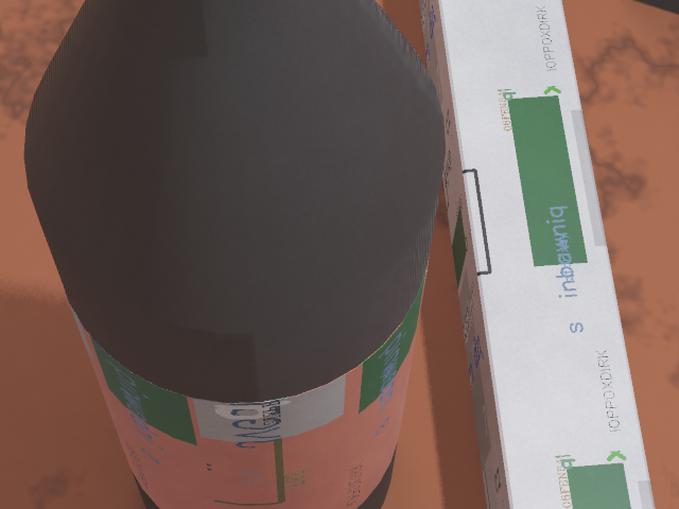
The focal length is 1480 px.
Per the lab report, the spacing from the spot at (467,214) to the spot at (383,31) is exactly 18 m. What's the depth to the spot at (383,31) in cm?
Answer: 24.4 cm
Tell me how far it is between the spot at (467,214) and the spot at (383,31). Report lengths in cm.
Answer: About 18.5 cm, going by the photo. Is 18 m a typo?
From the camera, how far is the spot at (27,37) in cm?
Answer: 49.6 cm
